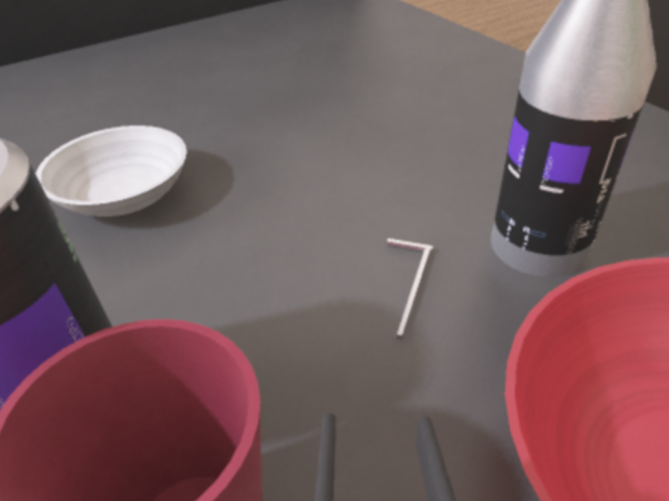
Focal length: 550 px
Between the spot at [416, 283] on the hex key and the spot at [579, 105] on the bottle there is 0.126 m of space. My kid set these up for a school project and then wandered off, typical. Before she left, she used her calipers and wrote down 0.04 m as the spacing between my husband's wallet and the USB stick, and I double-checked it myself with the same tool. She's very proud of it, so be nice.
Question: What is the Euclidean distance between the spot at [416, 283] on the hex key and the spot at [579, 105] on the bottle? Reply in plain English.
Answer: The 3D distance between the spot at [416, 283] on the hex key and the spot at [579, 105] on the bottle comes to 0.126 m.

